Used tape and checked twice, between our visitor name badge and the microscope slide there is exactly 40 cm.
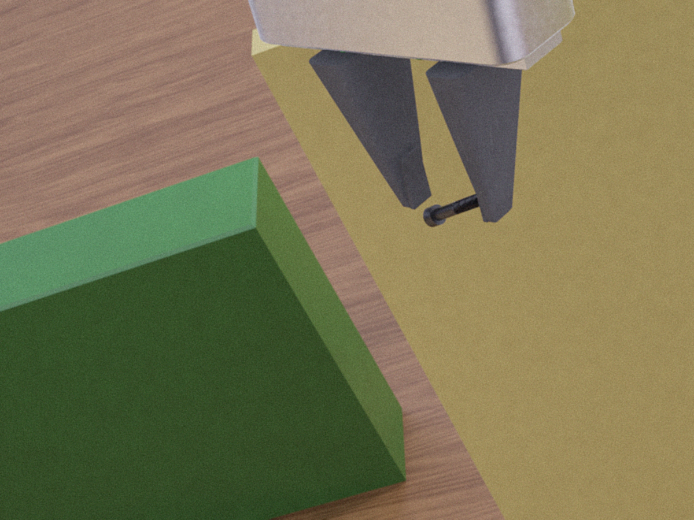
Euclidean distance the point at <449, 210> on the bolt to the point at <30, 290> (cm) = 140.5
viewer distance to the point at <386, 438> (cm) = 212.6
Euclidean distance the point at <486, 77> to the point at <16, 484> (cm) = 171.1
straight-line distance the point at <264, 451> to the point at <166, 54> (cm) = 127
